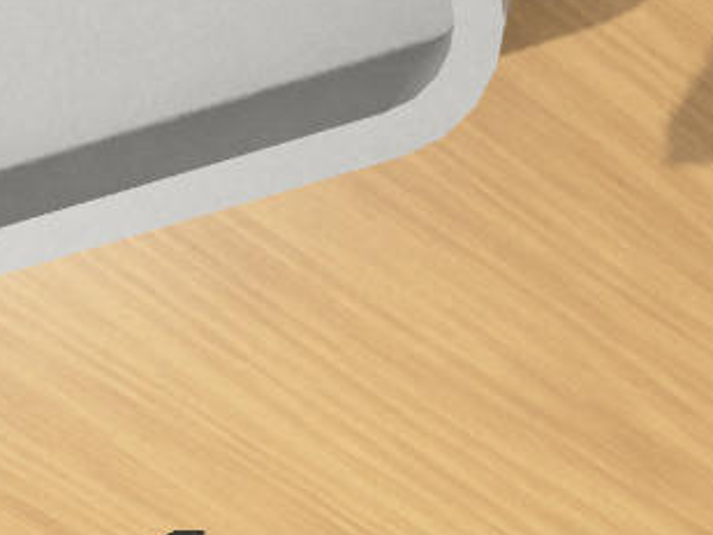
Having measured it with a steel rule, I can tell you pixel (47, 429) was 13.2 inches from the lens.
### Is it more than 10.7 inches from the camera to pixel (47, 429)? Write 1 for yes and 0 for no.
1

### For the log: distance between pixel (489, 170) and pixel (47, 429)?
5.3 inches

